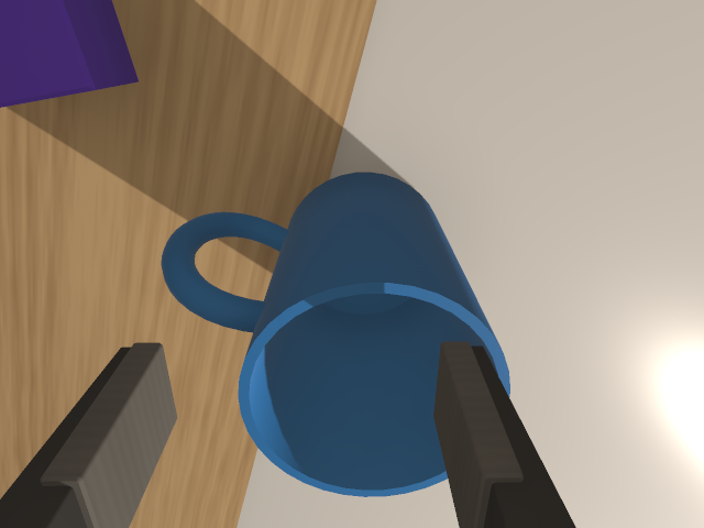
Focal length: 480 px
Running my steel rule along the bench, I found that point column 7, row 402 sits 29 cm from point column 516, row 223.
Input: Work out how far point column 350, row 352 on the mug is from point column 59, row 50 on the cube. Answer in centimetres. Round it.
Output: 15
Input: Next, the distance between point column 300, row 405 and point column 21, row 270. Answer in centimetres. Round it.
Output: 16
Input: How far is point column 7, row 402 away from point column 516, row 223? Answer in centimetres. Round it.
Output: 29
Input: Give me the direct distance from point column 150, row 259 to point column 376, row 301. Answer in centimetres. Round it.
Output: 11
